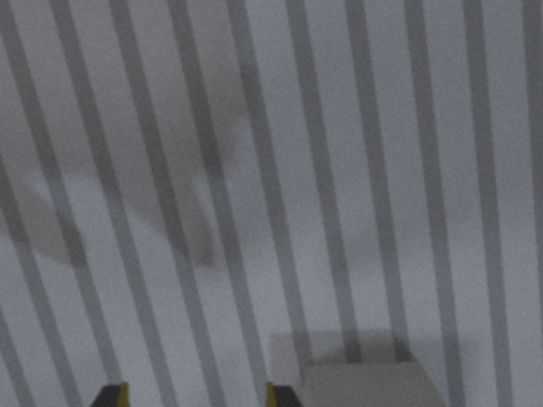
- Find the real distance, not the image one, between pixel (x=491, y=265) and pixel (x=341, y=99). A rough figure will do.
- 0.06 meters
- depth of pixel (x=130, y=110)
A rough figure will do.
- 0.15 meters
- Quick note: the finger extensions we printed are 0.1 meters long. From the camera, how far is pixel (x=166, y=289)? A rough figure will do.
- 0.16 meters
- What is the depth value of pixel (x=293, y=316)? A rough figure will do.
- 0.17 meters
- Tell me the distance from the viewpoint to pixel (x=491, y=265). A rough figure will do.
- 0.17 meters
